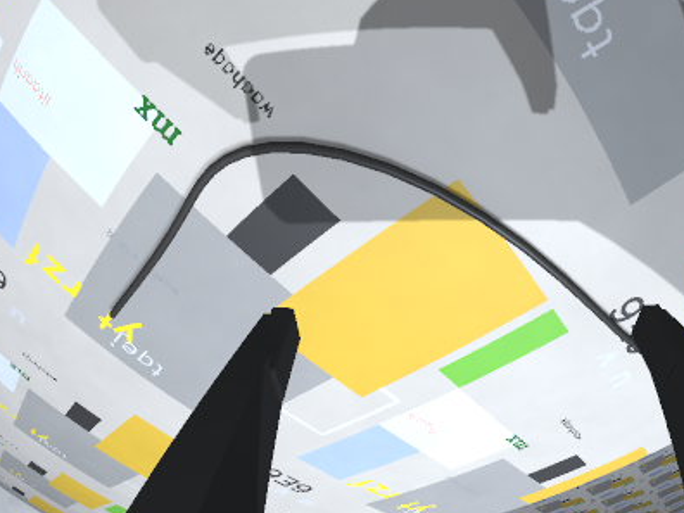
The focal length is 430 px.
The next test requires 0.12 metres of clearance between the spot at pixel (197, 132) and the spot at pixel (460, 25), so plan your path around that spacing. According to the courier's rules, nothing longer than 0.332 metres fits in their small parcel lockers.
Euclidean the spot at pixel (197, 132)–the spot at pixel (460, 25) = 0.102 metres
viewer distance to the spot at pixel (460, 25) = 0.121 metres
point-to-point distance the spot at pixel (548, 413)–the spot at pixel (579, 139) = 0.175 metres
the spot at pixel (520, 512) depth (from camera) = 1.821 metres
